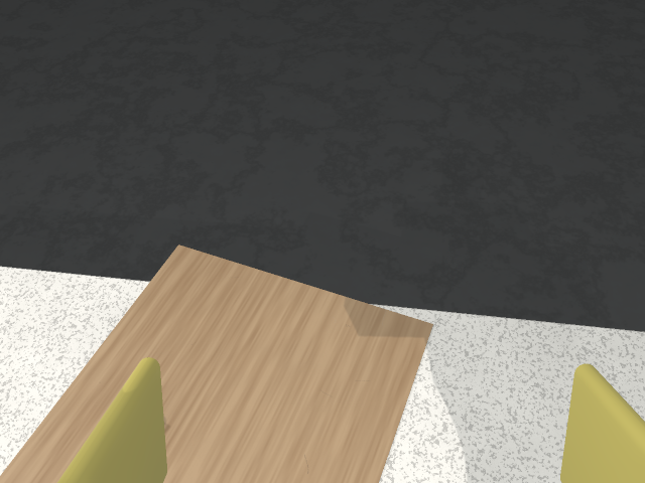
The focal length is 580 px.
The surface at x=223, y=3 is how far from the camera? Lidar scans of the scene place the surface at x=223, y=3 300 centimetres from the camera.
300 centimetres
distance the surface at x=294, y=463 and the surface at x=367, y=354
approx. 10.4 centimetres
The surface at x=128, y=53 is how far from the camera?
approx. 269.2 centimetres
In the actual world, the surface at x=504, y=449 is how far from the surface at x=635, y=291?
approx. 148.5 centimetres
